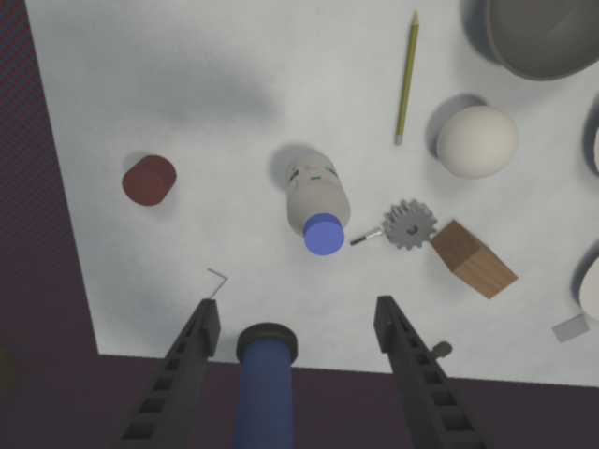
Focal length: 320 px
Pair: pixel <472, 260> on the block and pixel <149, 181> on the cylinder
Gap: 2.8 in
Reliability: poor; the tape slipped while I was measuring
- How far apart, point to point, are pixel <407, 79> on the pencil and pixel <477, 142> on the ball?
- Roughly 3.3 in
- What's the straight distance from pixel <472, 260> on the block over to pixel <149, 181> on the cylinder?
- Roughly 13.1 in
